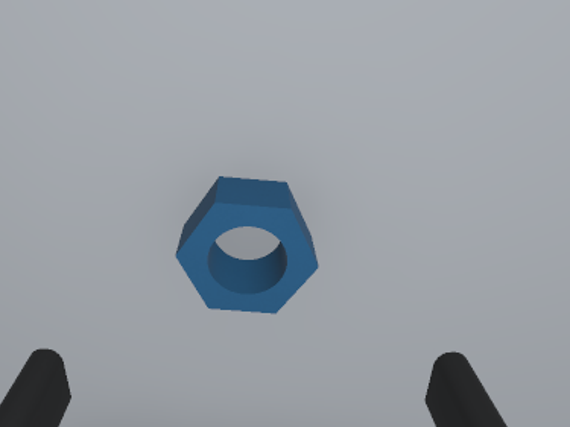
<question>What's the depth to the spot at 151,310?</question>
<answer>approximately 14.3cm</answer>
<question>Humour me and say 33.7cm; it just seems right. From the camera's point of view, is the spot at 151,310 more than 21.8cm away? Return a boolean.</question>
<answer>false</answer>
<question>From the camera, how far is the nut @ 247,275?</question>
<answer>approximately 12.9cm</answer>
